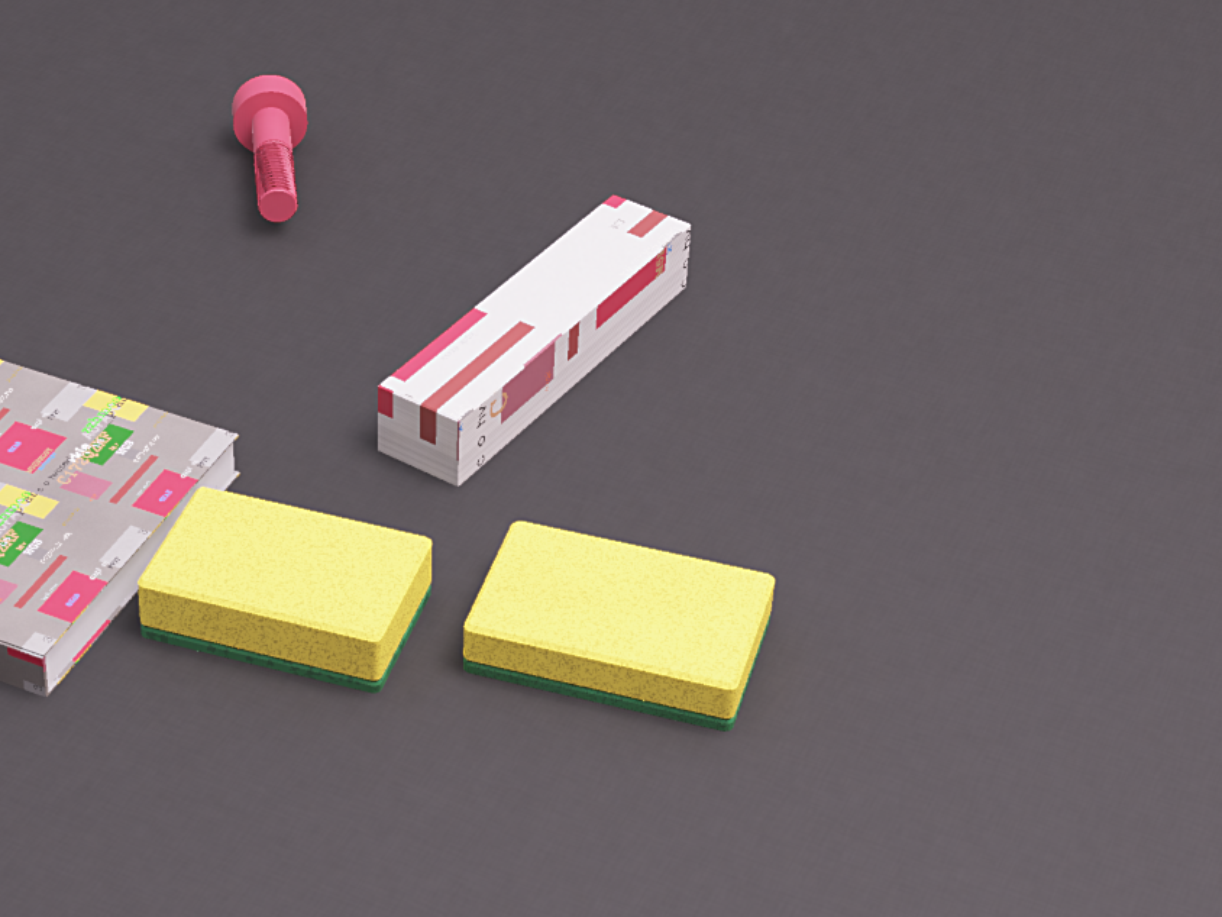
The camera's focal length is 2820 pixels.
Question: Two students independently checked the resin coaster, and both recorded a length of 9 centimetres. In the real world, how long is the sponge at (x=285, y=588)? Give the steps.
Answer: Distance ≈ 115.9 cm
Edge pixels: (154, 557), (417, 619)
Span in pixels = √((417 − 154)² + (619 − 557)²) = 270 px
Real span = distance × span in pixels ÷ focal length = 115.9 × 270 ÷ 2820 = 11.1 cm
